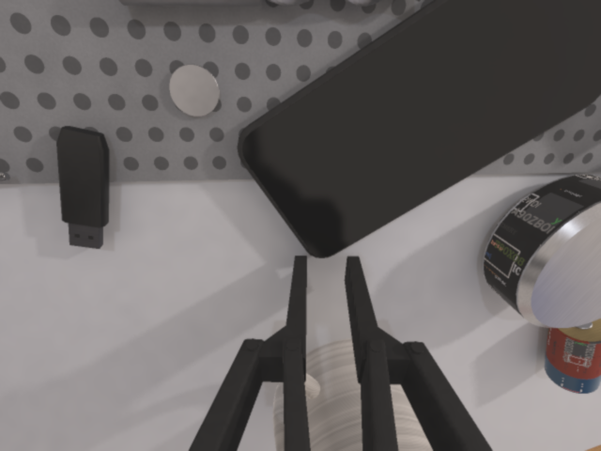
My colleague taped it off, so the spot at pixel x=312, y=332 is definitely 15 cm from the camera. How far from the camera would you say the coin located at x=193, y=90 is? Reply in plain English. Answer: Seen from the camera, the coin located at x=193, y=90 lies at a depth of 9 cm.
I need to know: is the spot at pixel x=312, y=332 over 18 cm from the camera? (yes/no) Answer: No
